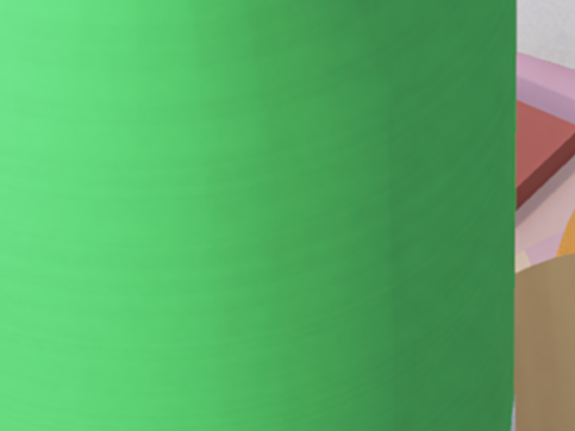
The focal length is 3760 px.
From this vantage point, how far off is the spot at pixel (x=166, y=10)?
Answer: 42.2 centimeters
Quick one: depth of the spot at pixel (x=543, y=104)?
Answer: 80.4 centimeters
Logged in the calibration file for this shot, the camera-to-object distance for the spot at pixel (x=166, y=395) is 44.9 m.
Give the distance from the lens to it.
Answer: 44.9 m can't be right. It looks like about 44.9 centimeters.
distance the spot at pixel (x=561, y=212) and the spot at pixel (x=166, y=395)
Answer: 33.6 centimeters
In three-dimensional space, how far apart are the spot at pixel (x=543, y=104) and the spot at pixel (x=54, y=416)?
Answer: 36.2 centimeters
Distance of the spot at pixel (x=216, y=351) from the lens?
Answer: 44.5 centimeters
